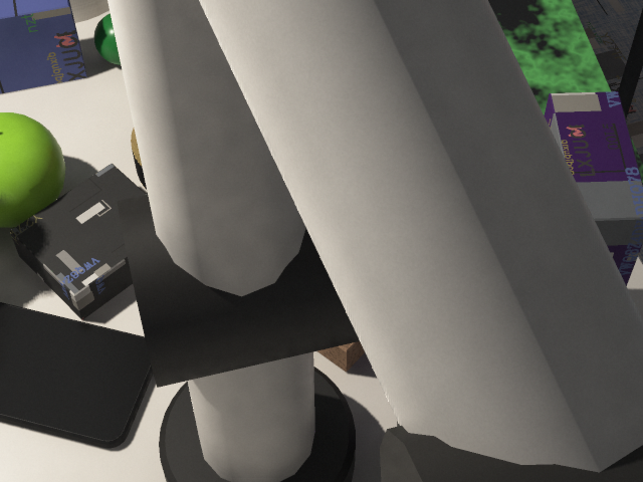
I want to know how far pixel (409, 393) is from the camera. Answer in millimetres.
Approx. 270 mm.

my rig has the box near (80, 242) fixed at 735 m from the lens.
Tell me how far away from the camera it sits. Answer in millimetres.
That 735 m doesn't fit this picture. I'd estimate 735 mm.

